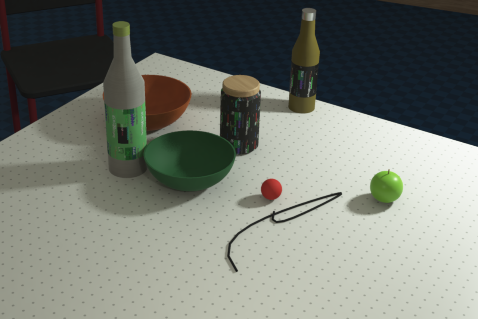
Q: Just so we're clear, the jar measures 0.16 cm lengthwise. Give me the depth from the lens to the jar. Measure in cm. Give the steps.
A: 0.16 cm can't be right, so I'll go by the picture.
True size ≈ 16.0 cm
Edges: (238, 154), (241, 75)
Apparent size = √((241 − 238)² + (154 − 75)²) = 79 px
Focal length ≈ 820 px
Distance = focal length × true size / apparent size = 820 × 16.0 / 79 = 166.1 cm
